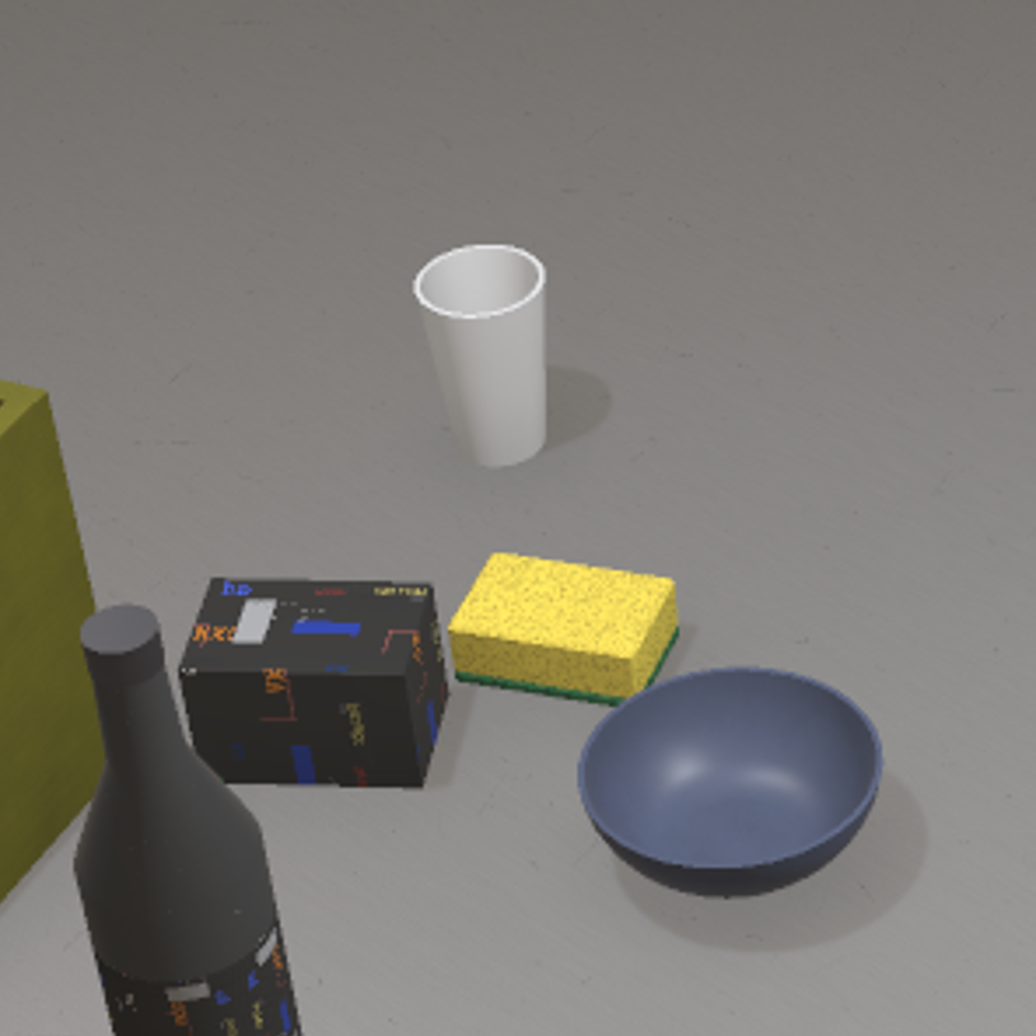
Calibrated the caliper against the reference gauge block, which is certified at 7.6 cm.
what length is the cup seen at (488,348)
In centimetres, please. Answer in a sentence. The overall length of the cup seen at (488,348) works out to 12cm.
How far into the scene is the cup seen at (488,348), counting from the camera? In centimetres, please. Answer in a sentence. The cup seen at (488,348) has a depth from the camera of 197cm.
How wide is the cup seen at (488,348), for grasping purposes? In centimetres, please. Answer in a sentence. The cup seen at (488,348) has a width of 6cm.
